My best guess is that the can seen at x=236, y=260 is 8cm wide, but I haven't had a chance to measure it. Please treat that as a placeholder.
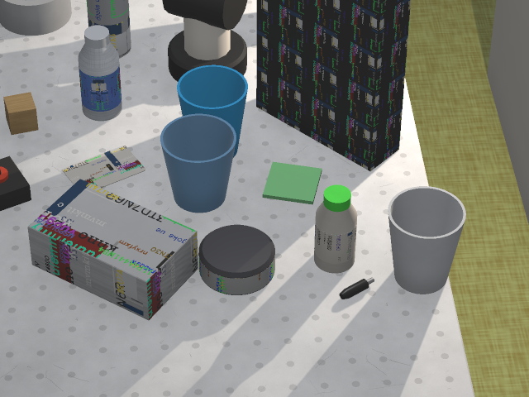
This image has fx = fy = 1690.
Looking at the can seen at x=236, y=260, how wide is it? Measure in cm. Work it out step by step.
Depth ≈ 185.9 cm
Endpoints: (198, 260), (274, 260)
Size in the image = 274 - 198 = 76 px
True size = depth * size in the image / focal length = 185.9 * 76 / 1690 = 8.4 cm
